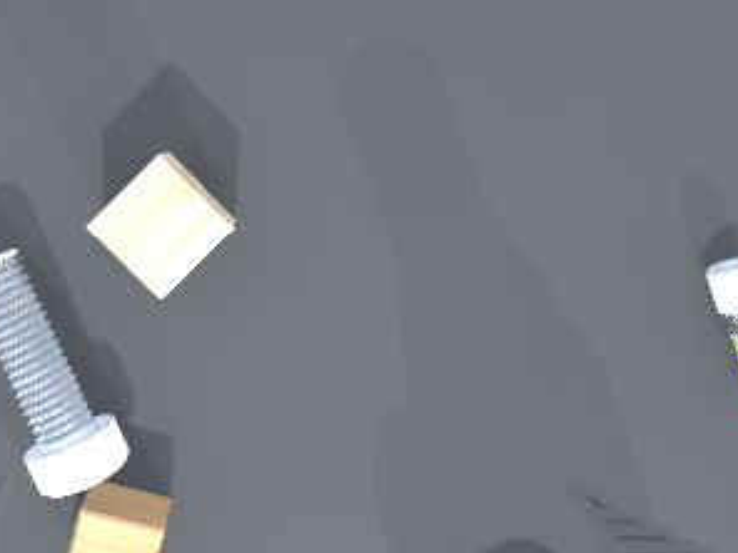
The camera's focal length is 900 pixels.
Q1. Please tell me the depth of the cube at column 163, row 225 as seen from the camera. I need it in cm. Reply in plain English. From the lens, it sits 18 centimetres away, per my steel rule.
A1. Depth: 18 centimetres.

